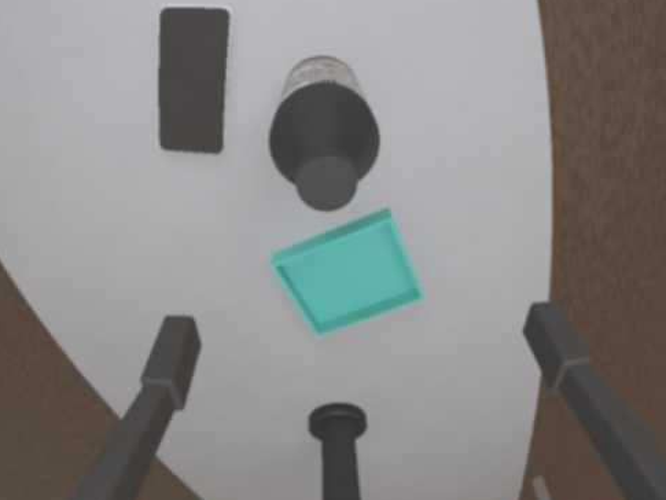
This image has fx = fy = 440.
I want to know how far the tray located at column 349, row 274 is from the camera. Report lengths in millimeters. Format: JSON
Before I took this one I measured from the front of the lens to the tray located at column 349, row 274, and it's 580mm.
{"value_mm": 580}
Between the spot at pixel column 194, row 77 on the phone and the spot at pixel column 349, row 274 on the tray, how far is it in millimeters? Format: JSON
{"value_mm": 314}
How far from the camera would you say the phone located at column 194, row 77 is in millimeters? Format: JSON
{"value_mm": 425}
